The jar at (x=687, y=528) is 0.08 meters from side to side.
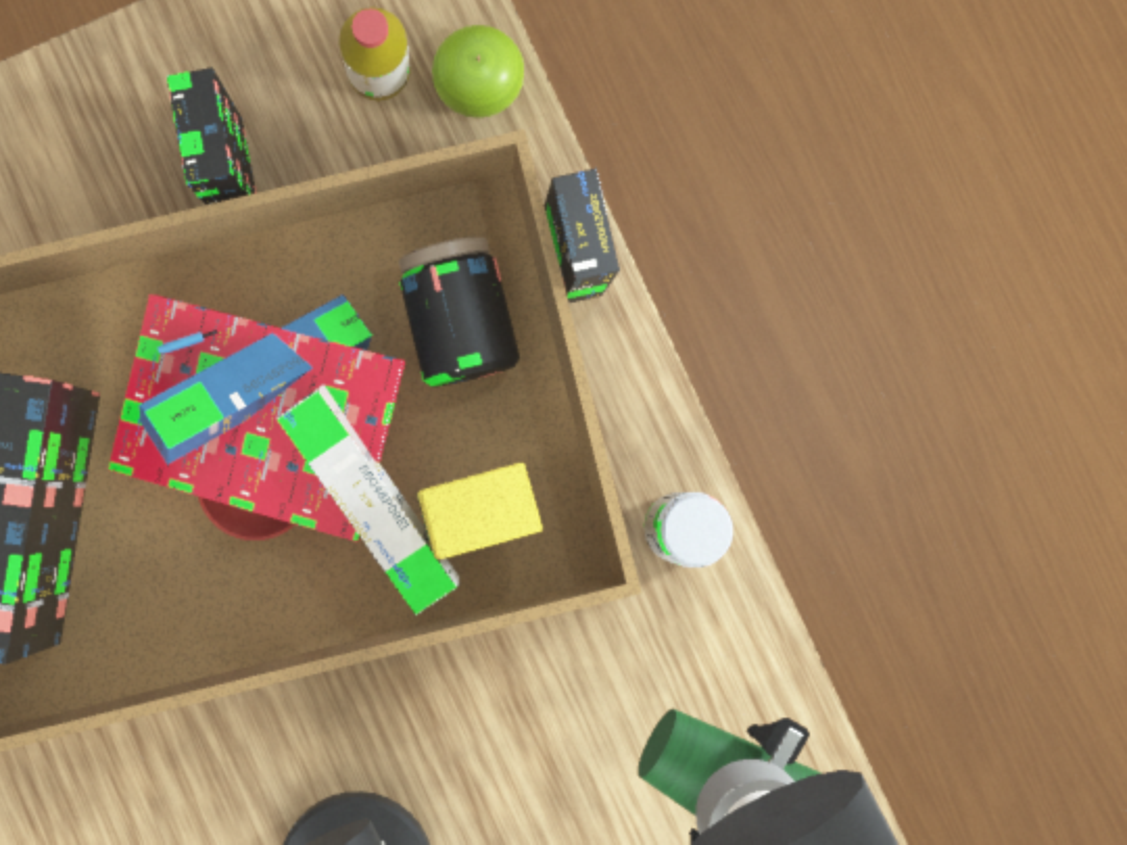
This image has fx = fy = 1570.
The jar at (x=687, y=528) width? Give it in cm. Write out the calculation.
Actual size = 8.0 cm (as stated)
There's nothing to calculate: the width is 8.0 cm.
